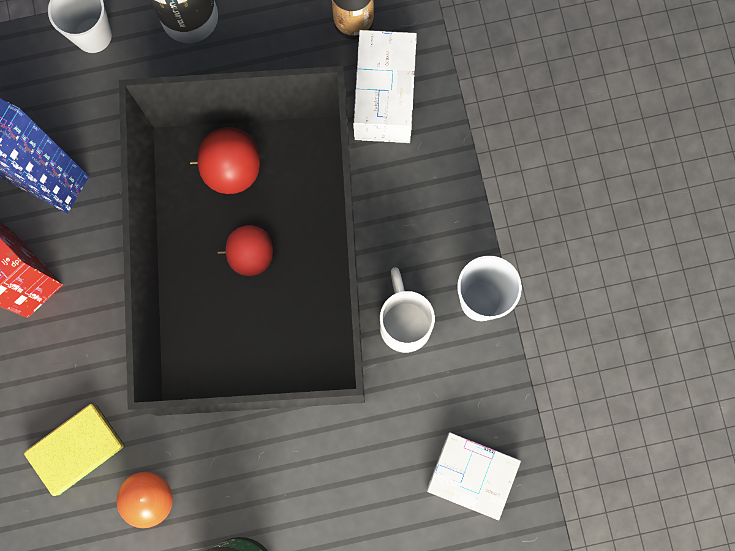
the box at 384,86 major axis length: 0.5 ft.
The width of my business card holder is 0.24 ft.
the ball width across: 0.2 ft.
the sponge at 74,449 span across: 0.2 ft.
